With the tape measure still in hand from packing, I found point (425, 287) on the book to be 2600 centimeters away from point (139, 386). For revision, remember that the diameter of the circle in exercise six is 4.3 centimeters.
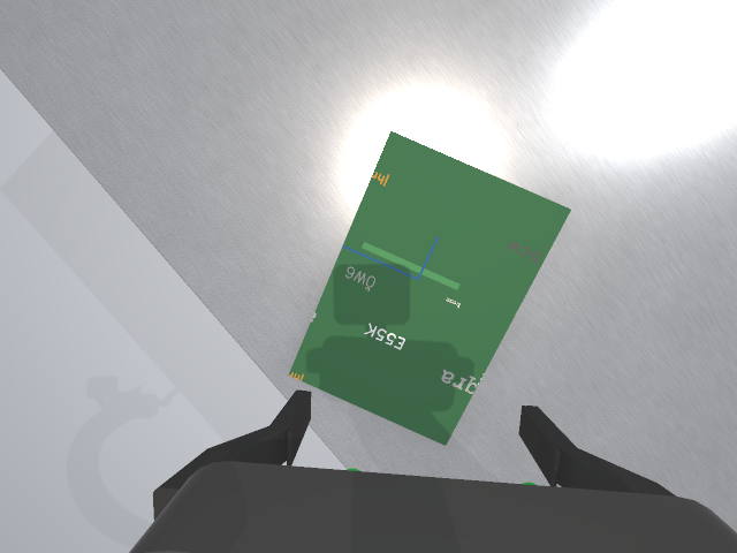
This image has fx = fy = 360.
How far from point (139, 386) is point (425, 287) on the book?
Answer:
That 2600 centimeters doesn't fit this picture. I'd estimate 141.9 centimeters.
